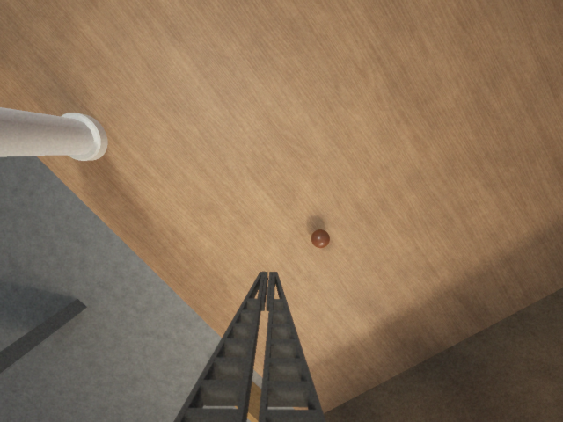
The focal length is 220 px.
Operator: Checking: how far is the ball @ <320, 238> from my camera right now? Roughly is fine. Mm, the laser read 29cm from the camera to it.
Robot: 29cm
